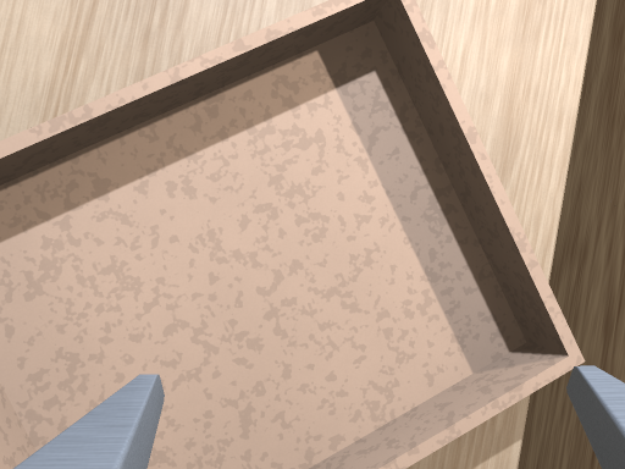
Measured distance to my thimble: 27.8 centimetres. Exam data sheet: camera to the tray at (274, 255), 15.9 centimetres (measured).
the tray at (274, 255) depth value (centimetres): 15.9
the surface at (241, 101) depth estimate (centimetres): 15.8
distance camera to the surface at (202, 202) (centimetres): 15.6
